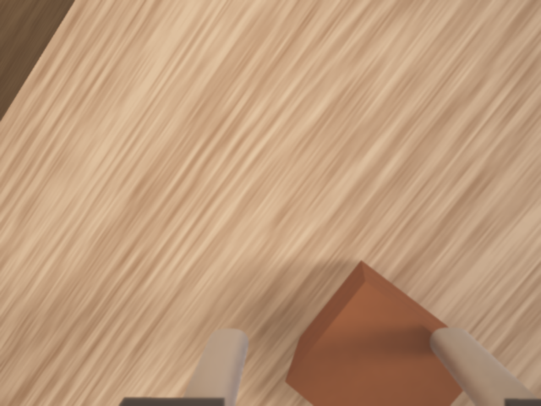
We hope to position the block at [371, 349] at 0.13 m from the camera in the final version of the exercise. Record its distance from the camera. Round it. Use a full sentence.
In camera coordinates, the block at [371, 349] has a depth of 0.15 m.
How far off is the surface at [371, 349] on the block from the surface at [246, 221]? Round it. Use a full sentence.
Going straight from the surface at [371, 349] on the block to the surface at [246, 221] covers 0.09 m.
